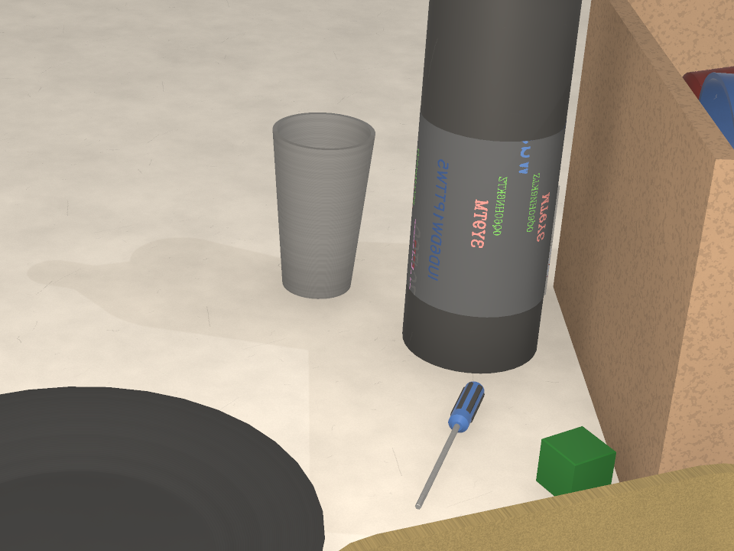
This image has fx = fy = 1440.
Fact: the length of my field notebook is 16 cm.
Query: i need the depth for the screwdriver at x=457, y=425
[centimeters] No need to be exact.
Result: 83 cm
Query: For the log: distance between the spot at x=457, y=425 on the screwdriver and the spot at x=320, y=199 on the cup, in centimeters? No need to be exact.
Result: 19 cm
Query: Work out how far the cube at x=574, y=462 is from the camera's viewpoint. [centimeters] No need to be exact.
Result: 76 cm
